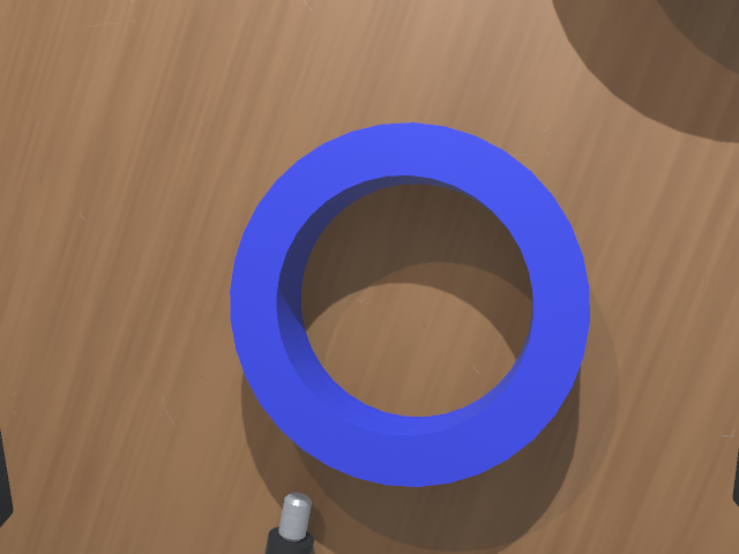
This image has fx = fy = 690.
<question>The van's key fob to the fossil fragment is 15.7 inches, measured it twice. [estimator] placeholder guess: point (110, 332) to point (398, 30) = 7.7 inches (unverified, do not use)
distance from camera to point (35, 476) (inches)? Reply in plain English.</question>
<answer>10.2 inches.</answer>
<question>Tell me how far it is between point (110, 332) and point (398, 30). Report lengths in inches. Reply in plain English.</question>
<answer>5.7 inches</answer>
